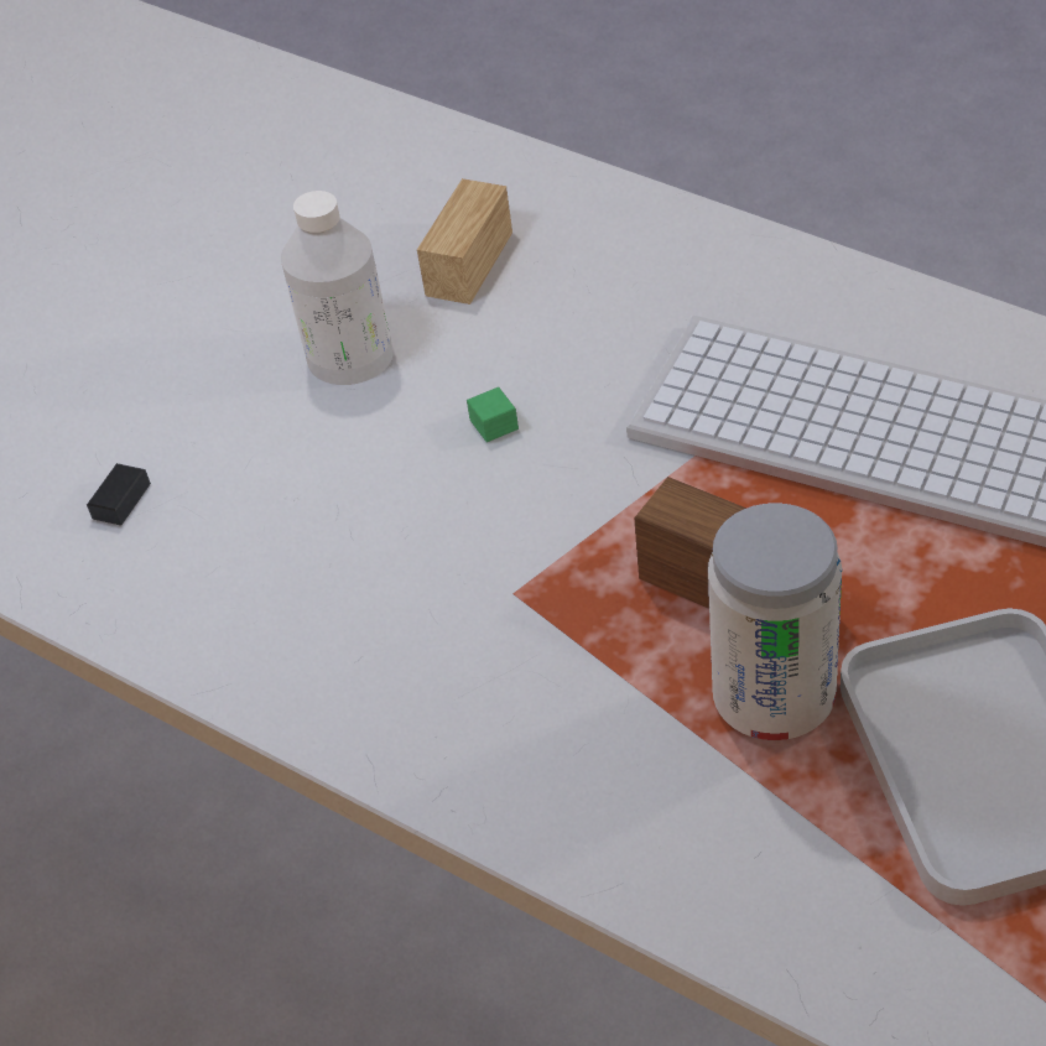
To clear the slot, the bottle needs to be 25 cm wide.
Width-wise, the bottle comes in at 6.2 cm.
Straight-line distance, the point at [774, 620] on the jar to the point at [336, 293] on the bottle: 45.3 cm.
